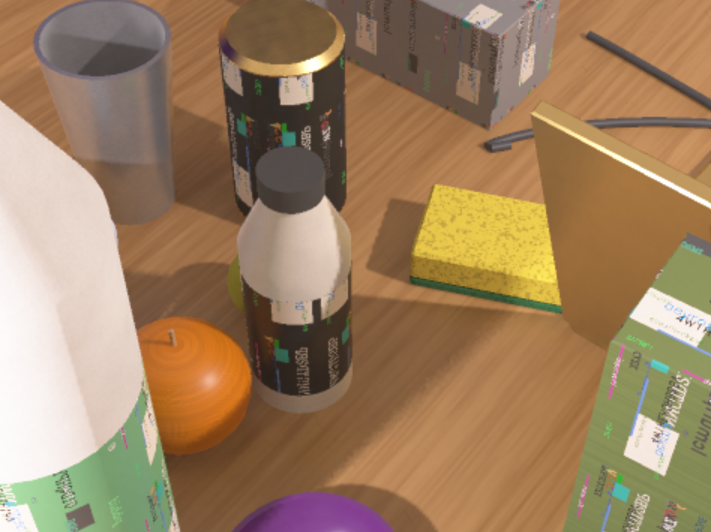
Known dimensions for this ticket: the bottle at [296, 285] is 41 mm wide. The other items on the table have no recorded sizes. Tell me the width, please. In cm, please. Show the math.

Actual span ~ 4.1 cm, as given
No estimate is needed, so the answer is 4.1 cm.
